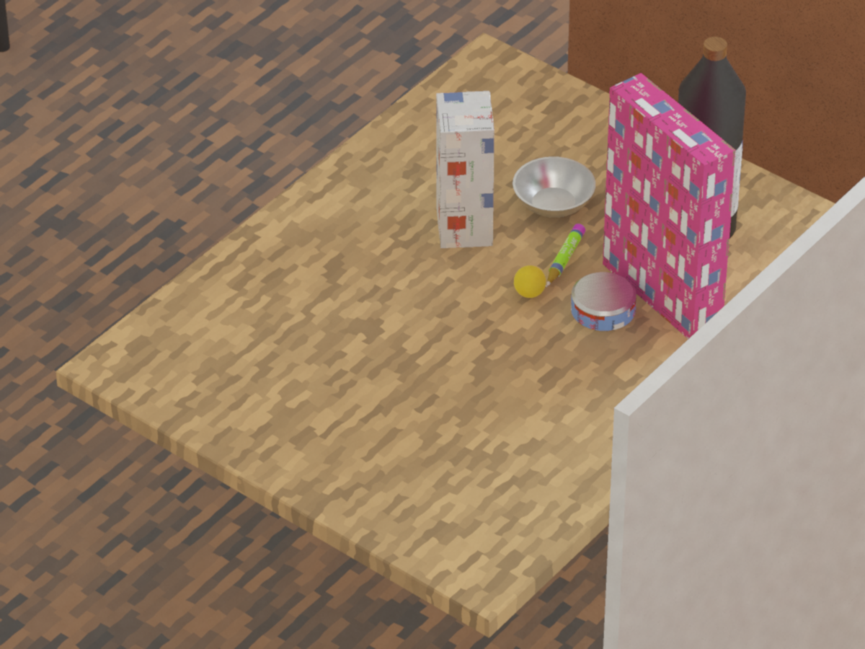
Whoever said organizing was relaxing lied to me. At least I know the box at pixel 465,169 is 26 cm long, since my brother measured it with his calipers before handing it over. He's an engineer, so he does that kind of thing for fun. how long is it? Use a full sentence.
The longest visible dimension of the box at pixel 465,169 is 26 cm.
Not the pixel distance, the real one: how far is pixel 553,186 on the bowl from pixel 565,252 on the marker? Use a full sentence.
In the real scene, pixel 553,186 on the bowl and pixel 565,252 on the marker are separated by 18 cm, point to point.
